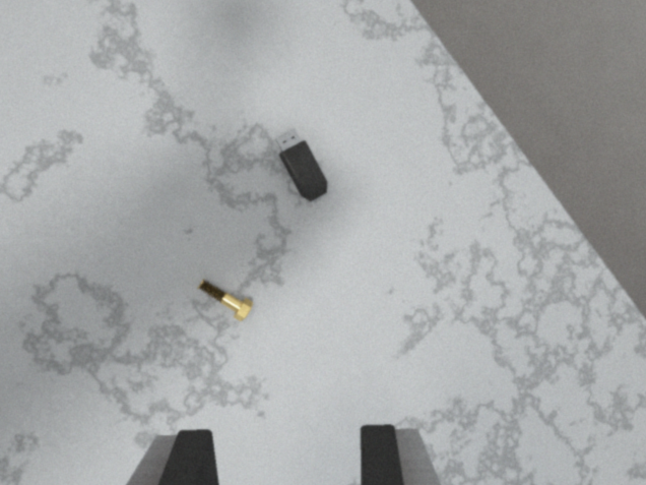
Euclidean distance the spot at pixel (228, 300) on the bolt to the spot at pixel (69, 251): 96 millimeters
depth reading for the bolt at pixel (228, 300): 340 millimeters
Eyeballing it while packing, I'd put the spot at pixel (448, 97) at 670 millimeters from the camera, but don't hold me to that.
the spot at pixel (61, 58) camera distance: 329 millimeters
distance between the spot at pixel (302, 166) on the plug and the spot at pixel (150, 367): 155 millimeters
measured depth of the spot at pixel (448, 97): 387 millimeters
